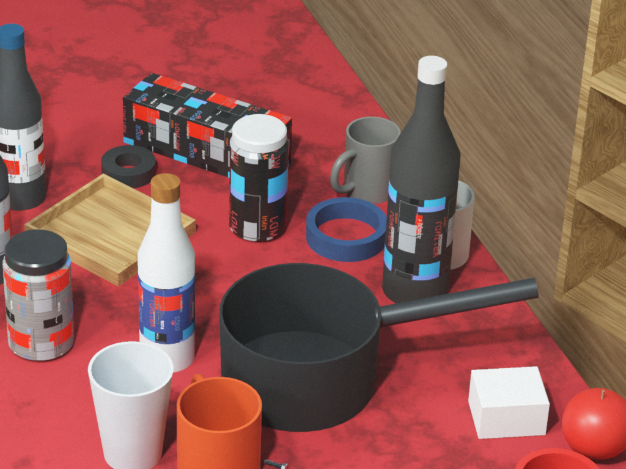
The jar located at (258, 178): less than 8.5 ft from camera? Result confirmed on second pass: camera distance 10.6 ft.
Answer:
no
